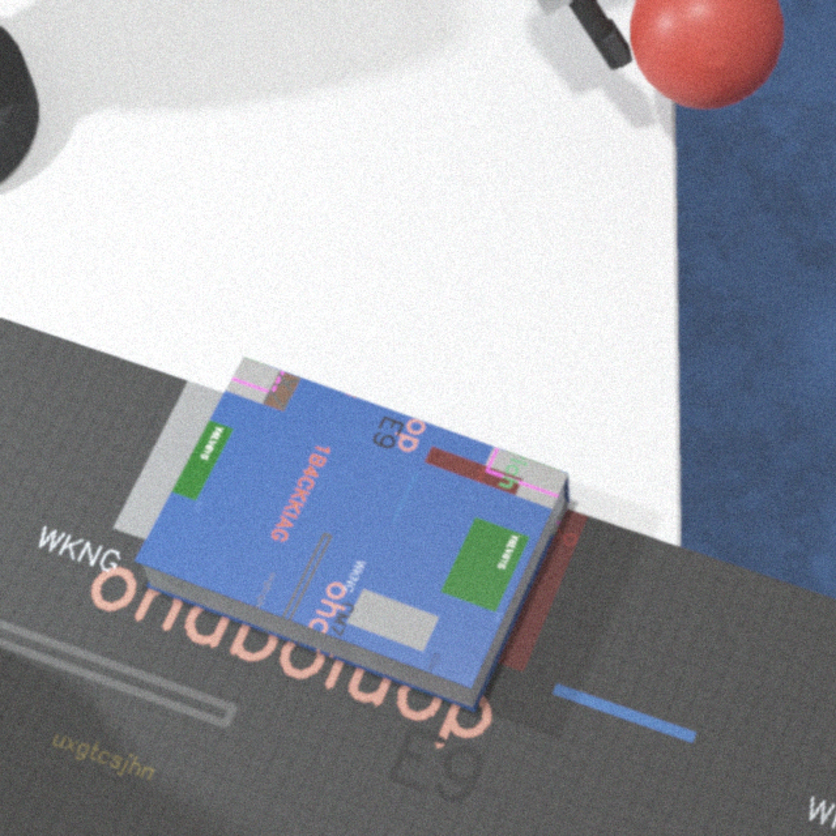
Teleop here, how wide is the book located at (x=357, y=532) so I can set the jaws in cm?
Around 12.3 centimetres across.
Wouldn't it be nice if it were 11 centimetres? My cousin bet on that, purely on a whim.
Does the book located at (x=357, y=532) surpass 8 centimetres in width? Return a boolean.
True
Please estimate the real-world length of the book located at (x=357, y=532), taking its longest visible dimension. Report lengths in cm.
It measures roughly 17.6 centimetres.
